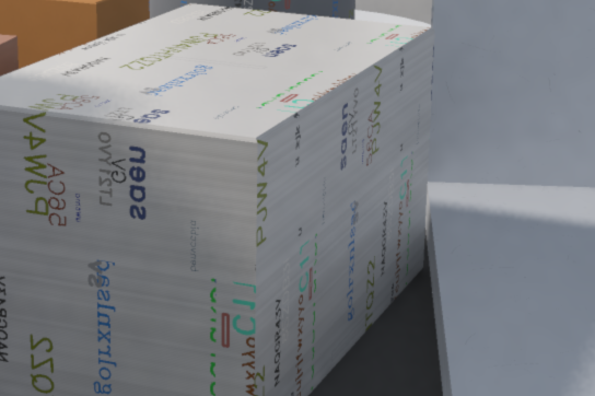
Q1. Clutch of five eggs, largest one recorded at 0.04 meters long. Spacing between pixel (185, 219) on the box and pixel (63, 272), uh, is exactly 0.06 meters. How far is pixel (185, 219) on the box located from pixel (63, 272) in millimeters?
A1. 60 mm

